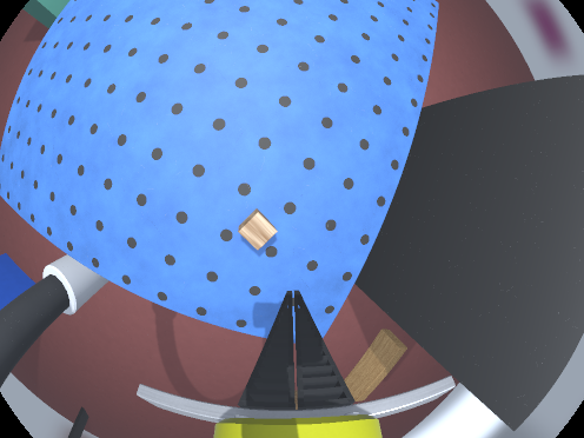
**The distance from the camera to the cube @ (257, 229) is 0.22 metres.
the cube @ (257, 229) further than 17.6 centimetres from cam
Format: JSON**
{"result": true}

